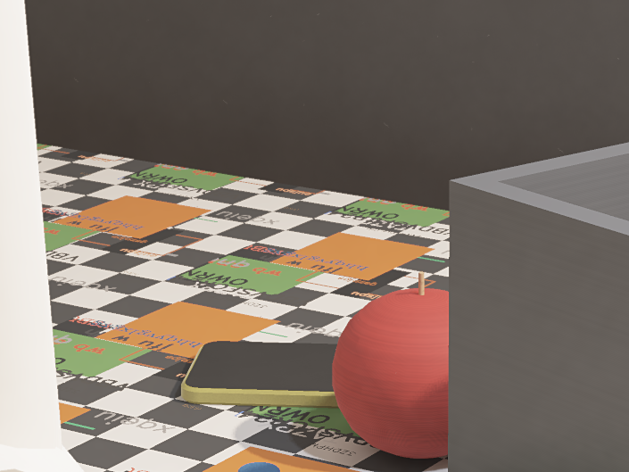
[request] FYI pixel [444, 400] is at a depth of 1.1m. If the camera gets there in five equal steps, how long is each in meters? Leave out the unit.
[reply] 0.22
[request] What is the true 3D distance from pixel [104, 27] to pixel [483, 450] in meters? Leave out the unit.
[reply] 0.871
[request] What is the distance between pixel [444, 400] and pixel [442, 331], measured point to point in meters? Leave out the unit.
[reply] 0.03
